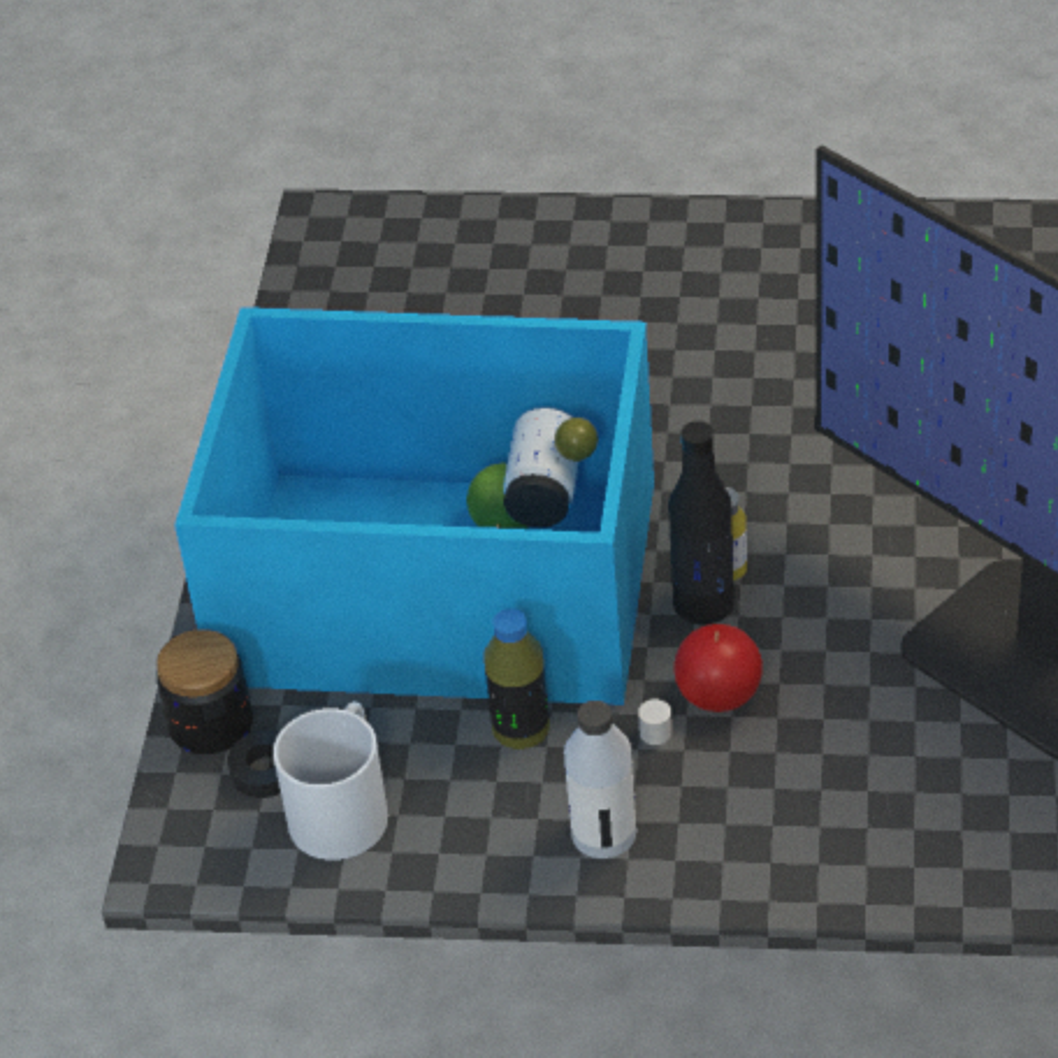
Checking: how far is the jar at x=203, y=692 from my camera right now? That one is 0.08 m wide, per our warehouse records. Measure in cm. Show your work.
Physical size ≈ 8.0 cm (given)
Edge pixels: (163, 701), (245, 682)
Apparent size = √((245 - 163)² + (701 - 682)²) = 84 px
Focal length ≈ 2840 px
Distance from the camera = focal length · physical size / apparent size = 2840 · 8.0 / 84 = 270.5 cm
